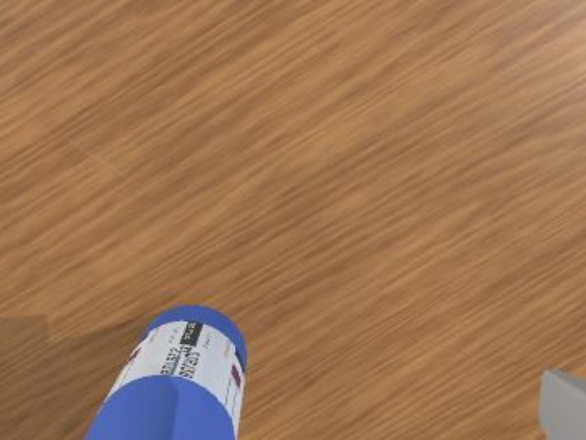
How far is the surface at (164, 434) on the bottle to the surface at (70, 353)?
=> 9 cm
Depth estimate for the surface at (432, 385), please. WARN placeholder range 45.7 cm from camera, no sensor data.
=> 23 cm
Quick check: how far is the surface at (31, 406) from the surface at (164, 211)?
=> 9.4 cm
